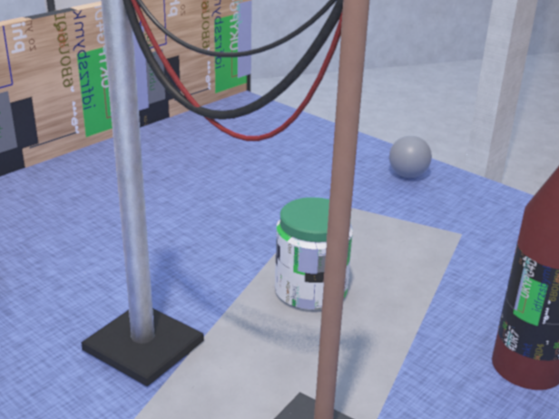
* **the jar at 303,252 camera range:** 83 cm.
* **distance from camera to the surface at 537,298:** 71.8 cm.
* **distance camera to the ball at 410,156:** 113.8 cm.
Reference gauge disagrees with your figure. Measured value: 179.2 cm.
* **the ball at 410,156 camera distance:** 179.2 cm.
